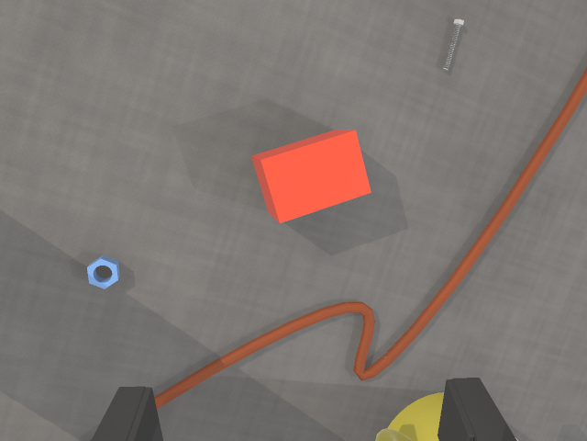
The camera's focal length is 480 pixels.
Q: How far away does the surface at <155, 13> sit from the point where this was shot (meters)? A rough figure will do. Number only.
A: 0.21
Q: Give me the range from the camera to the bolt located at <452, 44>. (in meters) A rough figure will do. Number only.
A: 0.24
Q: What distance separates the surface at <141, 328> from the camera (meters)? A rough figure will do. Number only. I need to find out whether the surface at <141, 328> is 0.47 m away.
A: 0.24
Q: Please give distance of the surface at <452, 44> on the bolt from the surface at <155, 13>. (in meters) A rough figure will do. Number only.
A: 0.14
